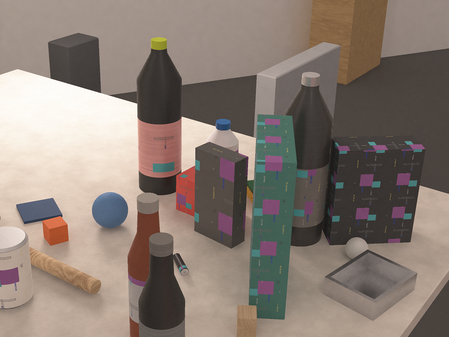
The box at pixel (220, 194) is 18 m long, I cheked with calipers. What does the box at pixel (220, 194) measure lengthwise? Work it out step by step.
18 m can't be right, so I'll go by the picture.
Distance from the camera ≈ 132.7 cm
Edges: (217, 241), (222, 146)
Span in pixels = √((222 - 217)² + (241 - 146)²) = 95 px
Focal length ≈ 740 px
Real span = distance from the camera · span in pixels / focal length = 132.7 · 95 / 740 = 17.0 cm
